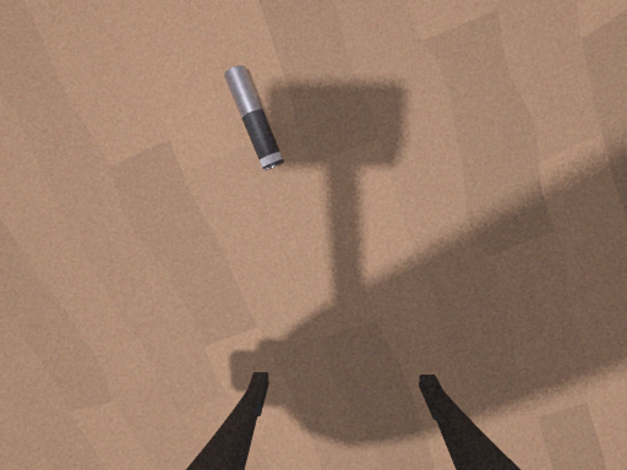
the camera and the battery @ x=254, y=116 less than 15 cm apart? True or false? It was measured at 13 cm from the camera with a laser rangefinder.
True

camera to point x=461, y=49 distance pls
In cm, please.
13 cm

